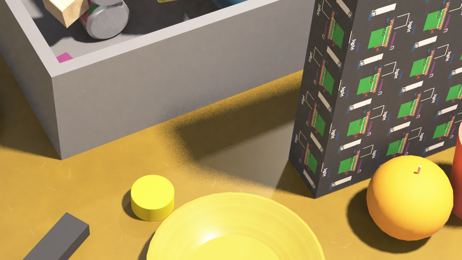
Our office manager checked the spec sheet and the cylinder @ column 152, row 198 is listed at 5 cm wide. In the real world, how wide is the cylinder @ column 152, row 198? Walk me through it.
Physical size ~ 5.0 cm (as stated)
Answer: 5.0 cm
